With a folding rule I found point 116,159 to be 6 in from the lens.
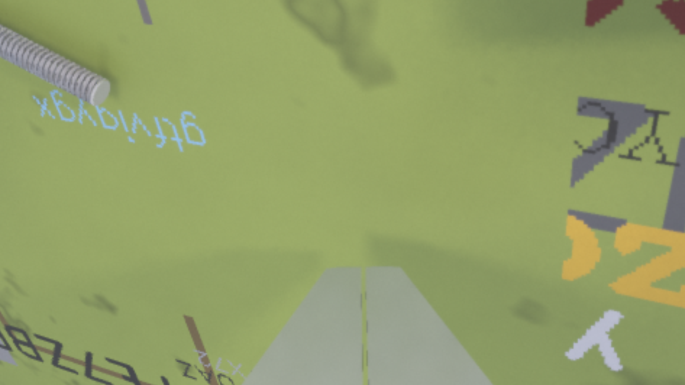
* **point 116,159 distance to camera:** 6 in
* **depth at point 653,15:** 3.4 in
